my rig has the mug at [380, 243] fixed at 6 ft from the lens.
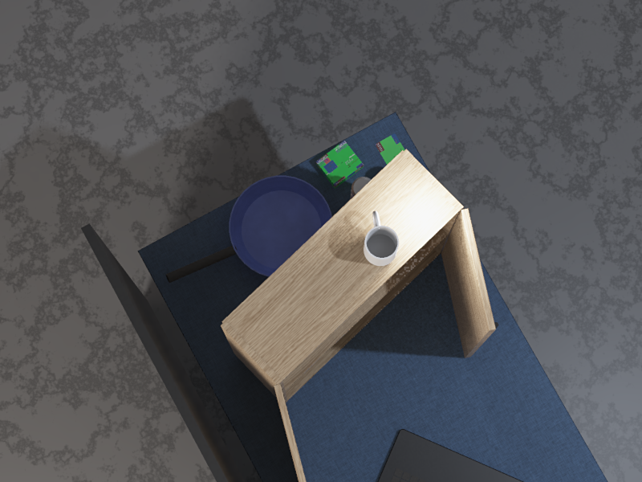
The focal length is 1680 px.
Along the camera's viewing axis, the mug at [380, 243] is 6 ft out.
